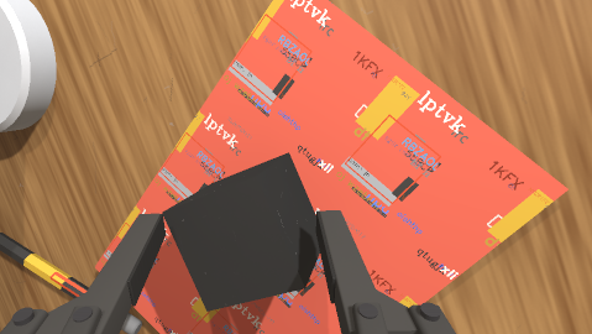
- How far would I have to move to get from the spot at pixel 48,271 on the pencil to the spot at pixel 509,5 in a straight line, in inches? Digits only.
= 11.6
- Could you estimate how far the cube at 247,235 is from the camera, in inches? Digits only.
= 5.4
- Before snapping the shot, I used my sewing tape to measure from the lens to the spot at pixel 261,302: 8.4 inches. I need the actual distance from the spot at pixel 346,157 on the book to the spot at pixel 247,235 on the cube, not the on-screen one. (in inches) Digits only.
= 2.5
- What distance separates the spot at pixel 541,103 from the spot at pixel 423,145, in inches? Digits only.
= 2
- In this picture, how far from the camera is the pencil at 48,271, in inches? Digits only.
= 10.1
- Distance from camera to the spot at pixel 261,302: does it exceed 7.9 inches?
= Yes.
